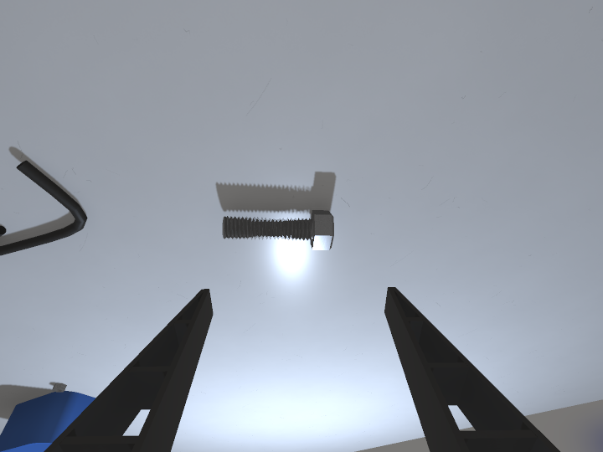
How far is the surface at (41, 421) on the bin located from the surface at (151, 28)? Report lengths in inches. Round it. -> 20 inches.
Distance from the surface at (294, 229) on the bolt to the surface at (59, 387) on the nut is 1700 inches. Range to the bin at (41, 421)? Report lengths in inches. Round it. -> 17 inches.
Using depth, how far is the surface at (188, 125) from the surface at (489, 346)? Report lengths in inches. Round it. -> 17 inches.
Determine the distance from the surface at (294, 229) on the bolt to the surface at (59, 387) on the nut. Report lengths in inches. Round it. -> That 1700 inches doesn't fit this picture. I'd estimate 16 inches.
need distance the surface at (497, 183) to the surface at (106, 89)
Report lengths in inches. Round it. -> 10 inches.
